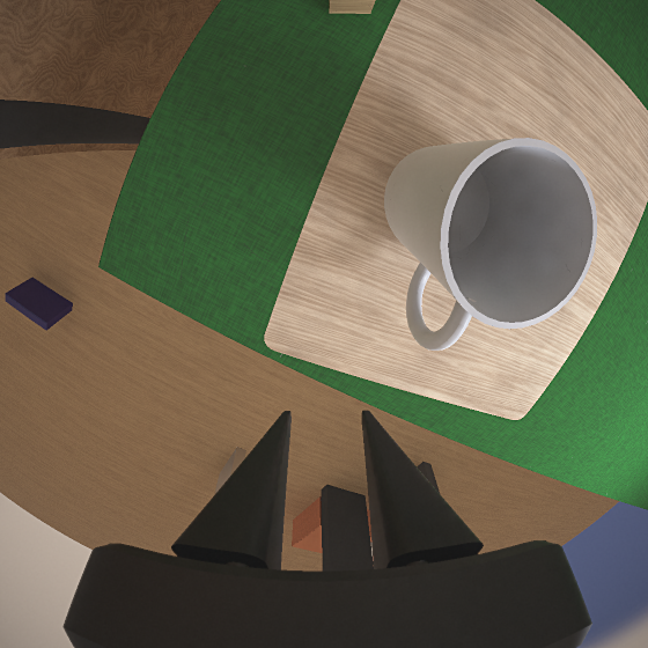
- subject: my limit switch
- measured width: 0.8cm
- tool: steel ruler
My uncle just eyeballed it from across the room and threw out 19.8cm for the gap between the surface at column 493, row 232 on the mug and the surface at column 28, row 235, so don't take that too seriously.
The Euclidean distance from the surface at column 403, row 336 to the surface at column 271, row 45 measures 23.1cm.
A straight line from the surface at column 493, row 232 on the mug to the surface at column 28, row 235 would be 170.5cm long.
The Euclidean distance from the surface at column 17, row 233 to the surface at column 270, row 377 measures 139.7cm.
